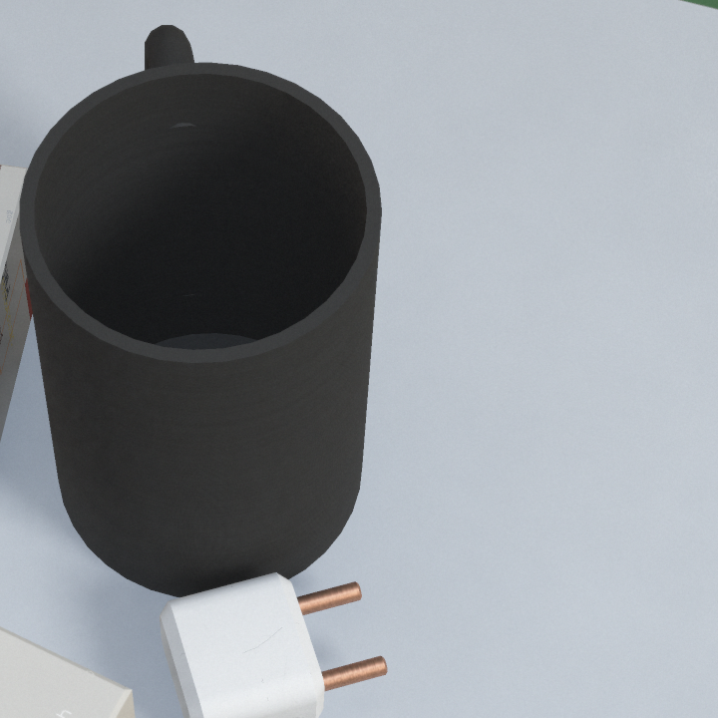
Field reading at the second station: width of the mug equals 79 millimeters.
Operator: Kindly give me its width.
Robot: 79 millimeters
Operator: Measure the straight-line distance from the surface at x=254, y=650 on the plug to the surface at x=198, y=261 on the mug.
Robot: 106 millimeters
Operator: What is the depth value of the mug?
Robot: 633 millimeters
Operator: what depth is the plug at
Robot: 594 millimeters
